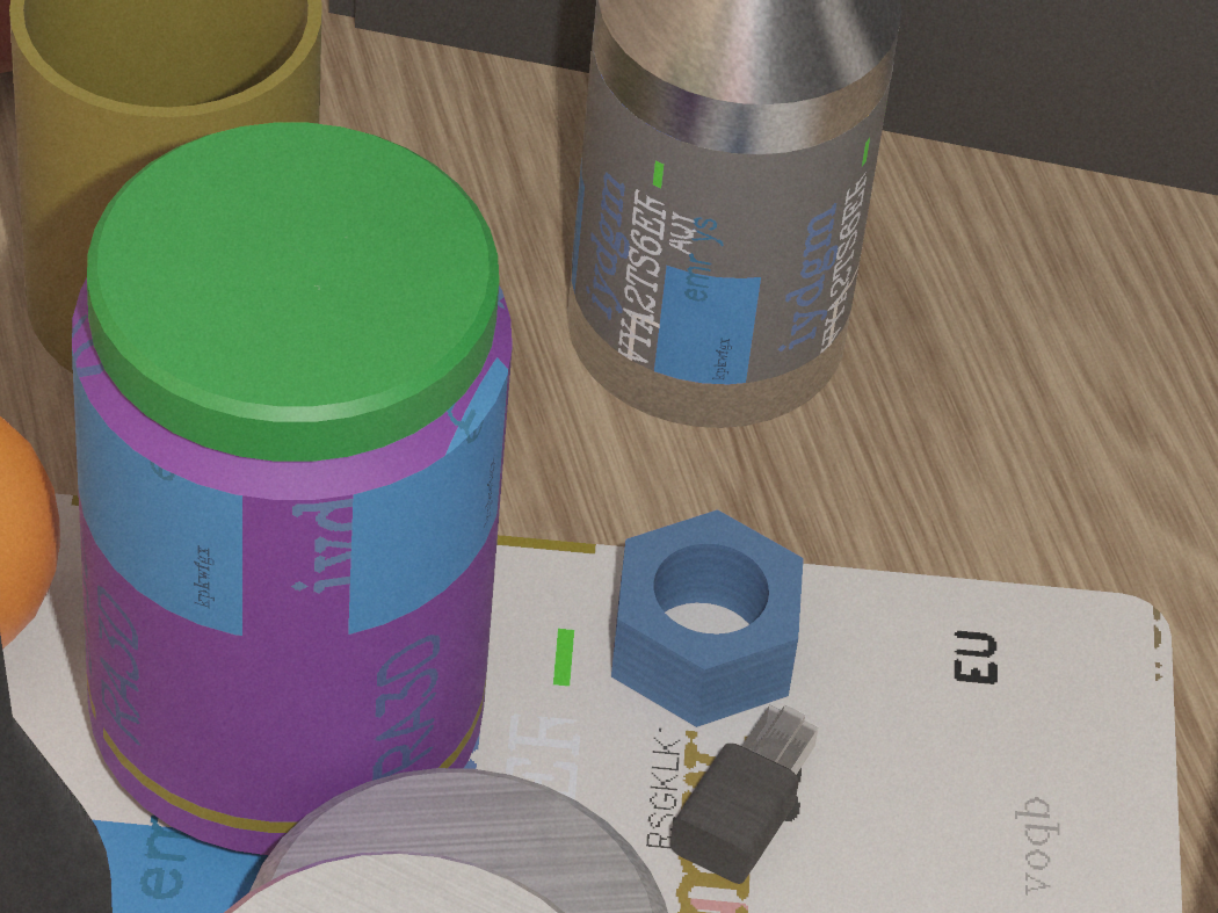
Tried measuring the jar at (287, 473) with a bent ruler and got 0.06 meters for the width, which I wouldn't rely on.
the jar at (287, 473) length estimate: 0.15 meters
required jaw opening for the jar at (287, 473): 0.08 meters
